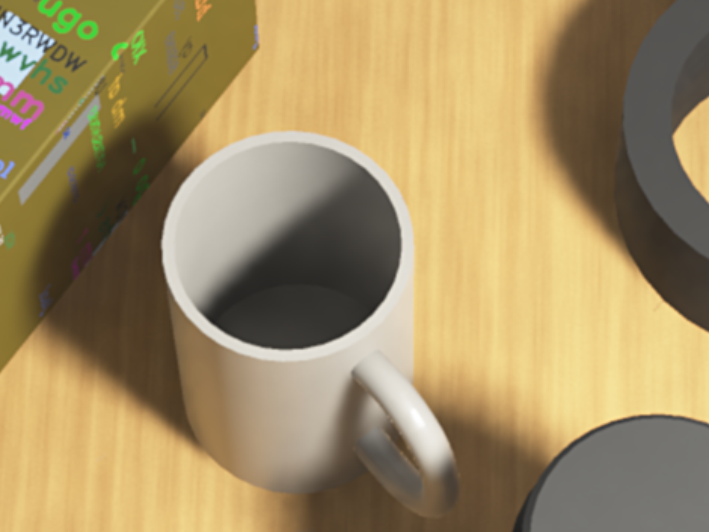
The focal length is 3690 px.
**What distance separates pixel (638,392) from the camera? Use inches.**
approximately 41 in

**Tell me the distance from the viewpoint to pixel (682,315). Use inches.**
approximately 41.4 in

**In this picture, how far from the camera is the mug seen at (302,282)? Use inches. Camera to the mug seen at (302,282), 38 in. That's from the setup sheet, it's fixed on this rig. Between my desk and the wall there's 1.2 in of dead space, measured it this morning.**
38 in

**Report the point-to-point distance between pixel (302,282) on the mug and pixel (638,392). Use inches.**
approximately 3.6 in

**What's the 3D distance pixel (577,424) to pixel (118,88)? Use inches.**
approximately 5.9 in

